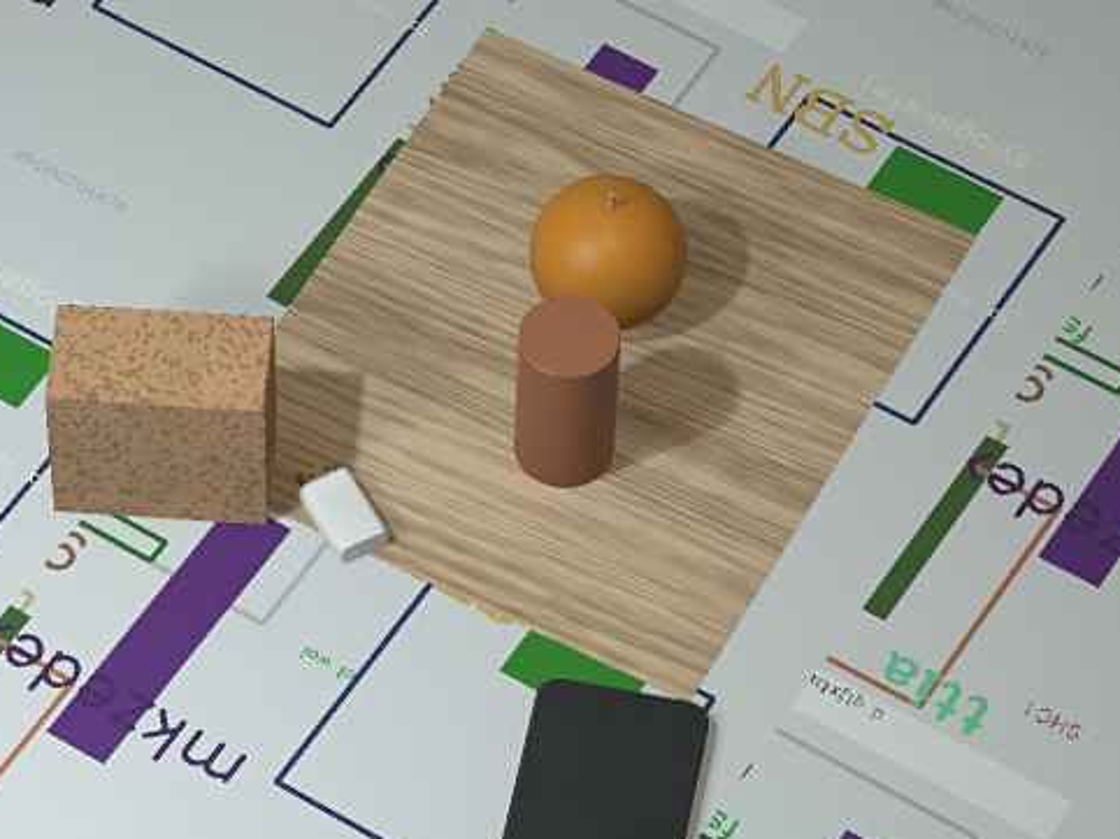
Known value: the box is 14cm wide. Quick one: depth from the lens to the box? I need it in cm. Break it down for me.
Physical size = 14.0 cm (your figure)
Edge pixels: (46, 407), (276, 421)
Apparent size = √((276 − 46)² + (421 − 407)²) = 230 px
Focal length ≈ 5390 px
Distance = focal length × physical size / apparent size = 5390 × 14.0 / 230 = 328.1 cm
